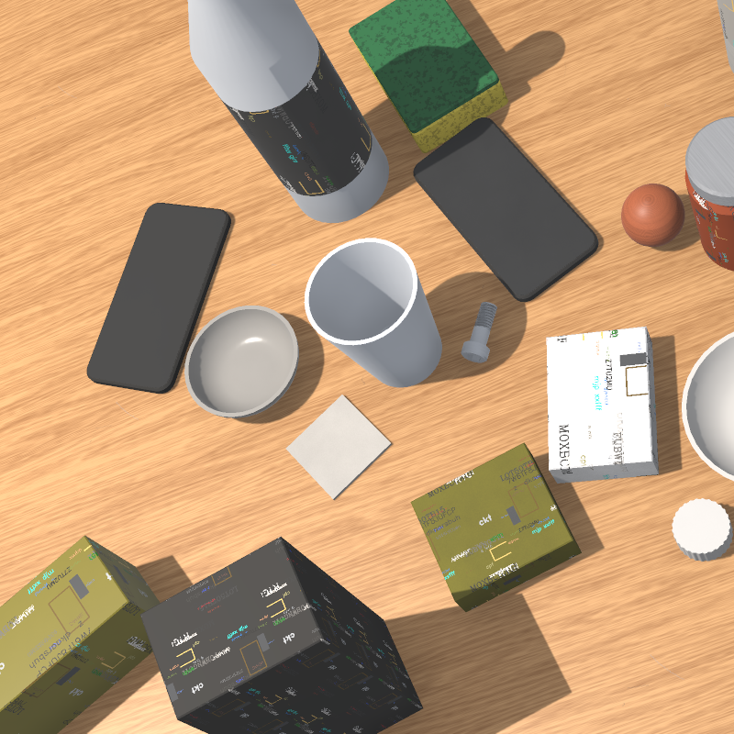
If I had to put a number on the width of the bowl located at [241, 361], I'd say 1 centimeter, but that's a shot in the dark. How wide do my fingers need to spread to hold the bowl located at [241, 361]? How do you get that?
Distance ≈ 105.2 cm
Endpoints: (199, 405), (284, 319)
Apparent span = sqrt((284 - 199)^2 + (405 - 319)^2) = 121 px
Focal length ≈ 1480 px
Real span = distance * apparent span / focal length = 105.2 * 121 / 1480 = 8.6 cm
